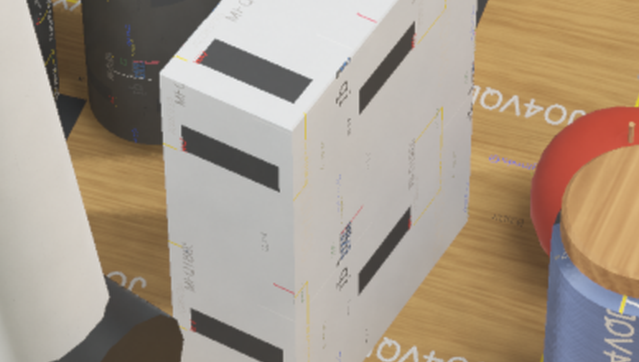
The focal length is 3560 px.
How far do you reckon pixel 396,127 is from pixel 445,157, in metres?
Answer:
About 0.073 meters.
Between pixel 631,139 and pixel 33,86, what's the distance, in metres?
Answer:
Estimated: 0.37 meters.
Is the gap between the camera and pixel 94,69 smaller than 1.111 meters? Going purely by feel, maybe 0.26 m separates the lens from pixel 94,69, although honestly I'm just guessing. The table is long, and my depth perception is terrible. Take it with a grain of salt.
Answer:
no
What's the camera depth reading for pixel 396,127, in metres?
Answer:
1.429 meters from the camera.
